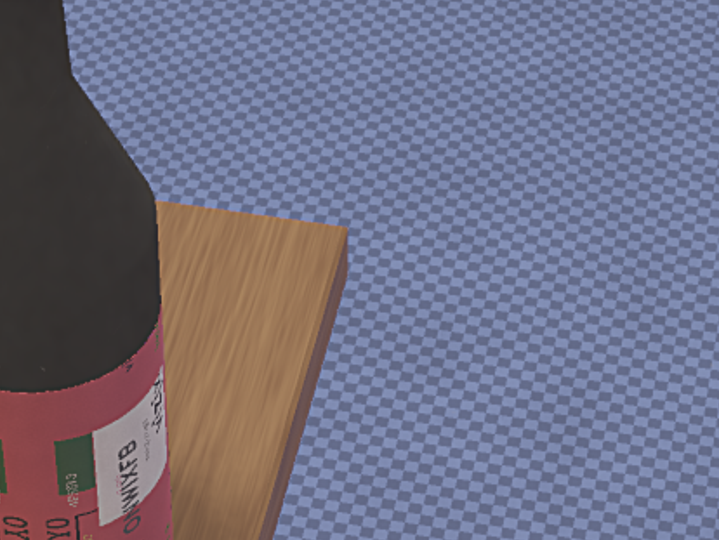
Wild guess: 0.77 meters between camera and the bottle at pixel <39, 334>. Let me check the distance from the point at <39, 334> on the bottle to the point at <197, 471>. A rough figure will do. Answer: It's about 0.21 meters.
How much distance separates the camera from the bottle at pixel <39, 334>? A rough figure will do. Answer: About 0.86 meters from the camera.
